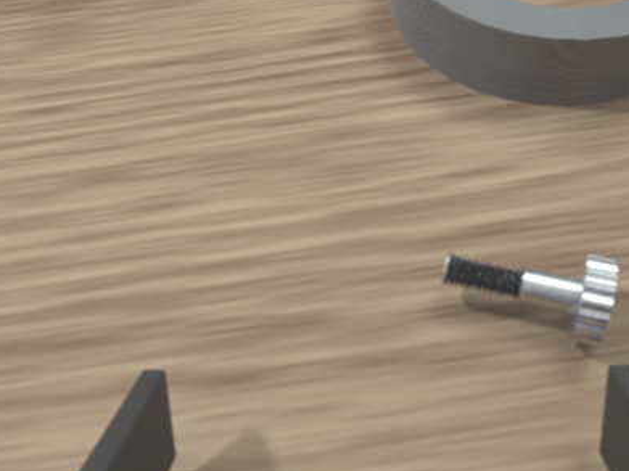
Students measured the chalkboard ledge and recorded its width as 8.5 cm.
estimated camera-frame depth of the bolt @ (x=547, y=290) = 14.7 cm.
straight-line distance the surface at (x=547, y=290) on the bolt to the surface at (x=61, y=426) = 10.9 cm.
